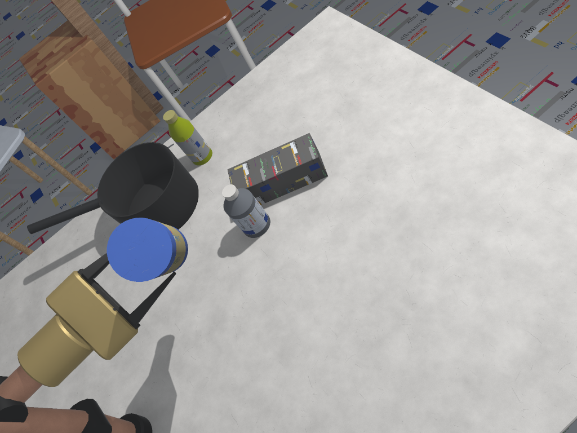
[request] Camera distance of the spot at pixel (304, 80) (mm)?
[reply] It's about 1283 mm away.
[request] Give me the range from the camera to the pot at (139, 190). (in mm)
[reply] 1286 mm from the camera.
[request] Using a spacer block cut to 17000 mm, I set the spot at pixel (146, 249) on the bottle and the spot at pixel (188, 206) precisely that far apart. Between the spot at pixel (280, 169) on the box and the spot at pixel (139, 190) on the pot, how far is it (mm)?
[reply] I'd say 420 mm.
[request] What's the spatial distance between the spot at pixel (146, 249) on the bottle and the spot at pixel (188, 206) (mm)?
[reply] That 17000 mm doesn't fit this picture. I'd estimate 571 mm.
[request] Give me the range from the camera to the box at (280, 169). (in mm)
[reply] The box at (280, 169) sits about 1068 mm away.
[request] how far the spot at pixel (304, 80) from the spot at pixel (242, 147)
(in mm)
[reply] I get 235 mm.
